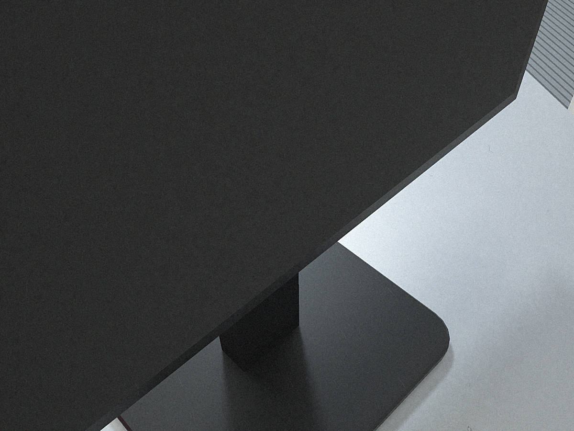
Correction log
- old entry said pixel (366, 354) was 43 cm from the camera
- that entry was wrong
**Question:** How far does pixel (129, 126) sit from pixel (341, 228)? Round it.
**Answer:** 19 cm

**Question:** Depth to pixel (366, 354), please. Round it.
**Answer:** 41 cm

